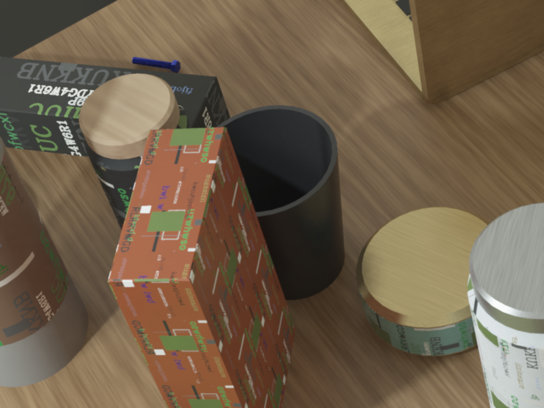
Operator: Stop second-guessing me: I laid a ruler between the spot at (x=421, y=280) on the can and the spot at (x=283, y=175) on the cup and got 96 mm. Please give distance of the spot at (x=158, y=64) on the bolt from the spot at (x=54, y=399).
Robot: 224 mm
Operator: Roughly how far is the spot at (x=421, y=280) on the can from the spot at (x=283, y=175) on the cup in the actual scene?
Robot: 96 mm
